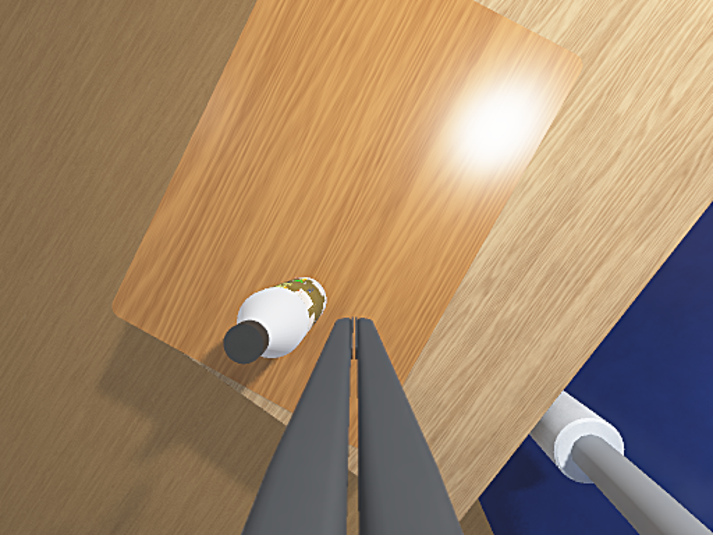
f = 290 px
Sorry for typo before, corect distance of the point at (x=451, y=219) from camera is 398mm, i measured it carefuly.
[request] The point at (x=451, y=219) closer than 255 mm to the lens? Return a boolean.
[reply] False
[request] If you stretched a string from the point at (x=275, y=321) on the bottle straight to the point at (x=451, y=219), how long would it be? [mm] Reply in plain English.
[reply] The 3D distance between the point at (x=275, y=321) on the bottle and the point at (x=451, y=219) comes to 273 mm.
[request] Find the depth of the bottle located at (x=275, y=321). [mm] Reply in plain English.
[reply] In camera coordinates, the bottle located at (x=275, y=321) has a depth of 245 mm.
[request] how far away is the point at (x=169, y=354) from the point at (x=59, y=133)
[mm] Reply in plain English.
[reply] Straight-line distance, the point at (x=59, y=133) to the point at (x=169, y=354): 908 mm.
